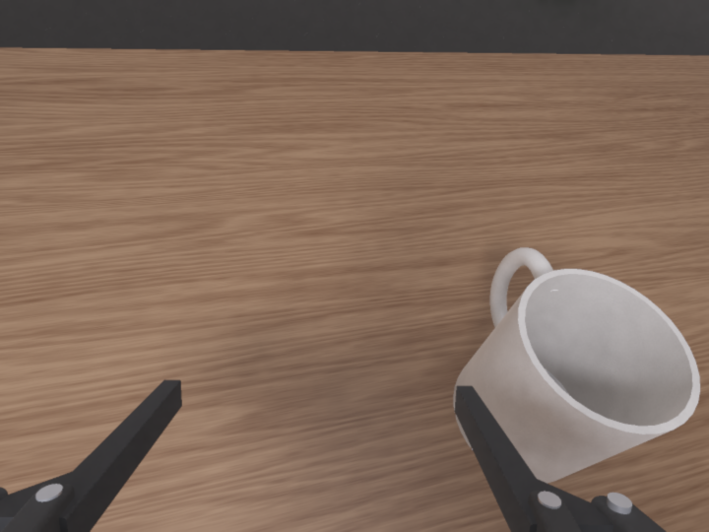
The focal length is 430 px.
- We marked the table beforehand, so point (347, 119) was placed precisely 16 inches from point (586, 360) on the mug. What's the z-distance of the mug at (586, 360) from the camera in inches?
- 13.2 inches
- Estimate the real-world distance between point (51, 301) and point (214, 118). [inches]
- 11.4 inches
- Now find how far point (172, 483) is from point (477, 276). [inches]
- 12.5 inches
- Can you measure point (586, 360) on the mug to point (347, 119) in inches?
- 16 inches
